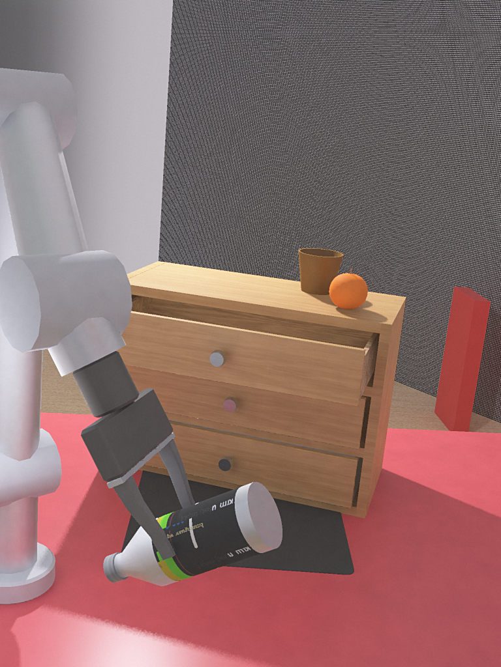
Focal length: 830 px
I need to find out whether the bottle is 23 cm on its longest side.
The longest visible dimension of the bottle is 20.2 cm.
